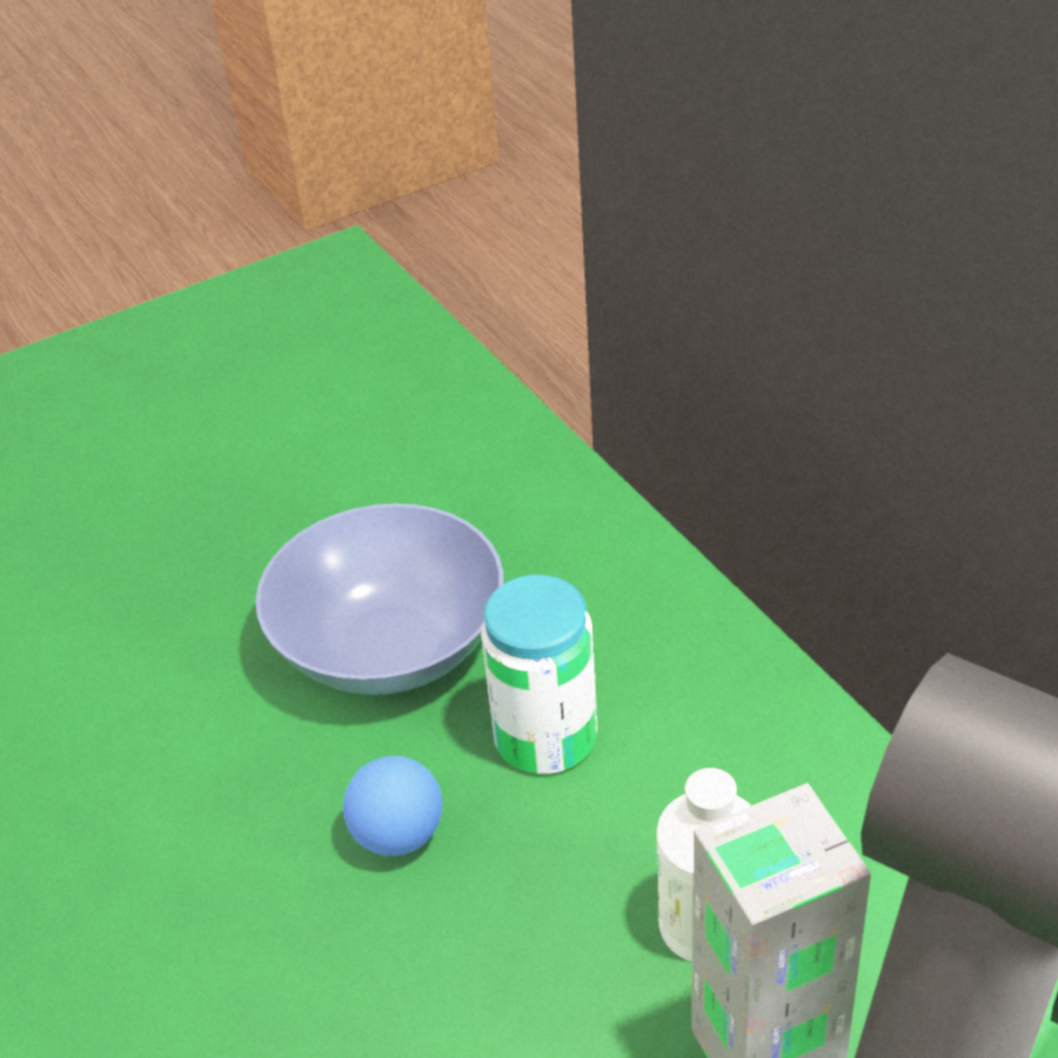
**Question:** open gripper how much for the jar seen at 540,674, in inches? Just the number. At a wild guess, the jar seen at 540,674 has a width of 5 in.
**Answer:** 3

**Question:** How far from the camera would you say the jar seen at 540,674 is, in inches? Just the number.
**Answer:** 43

